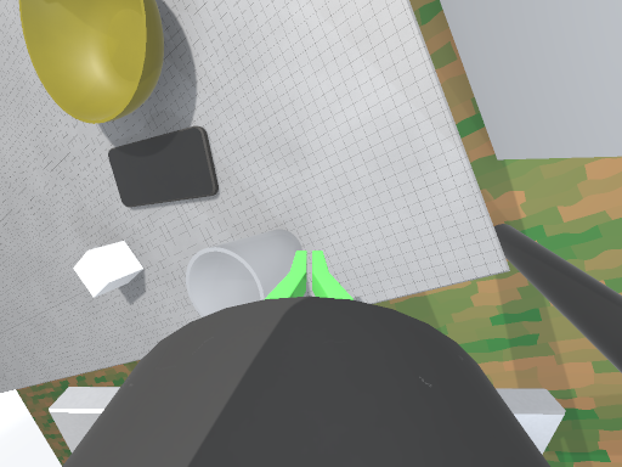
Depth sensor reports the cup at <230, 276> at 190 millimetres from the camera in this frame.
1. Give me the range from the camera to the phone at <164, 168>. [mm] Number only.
235
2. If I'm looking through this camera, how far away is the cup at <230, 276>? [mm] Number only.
190
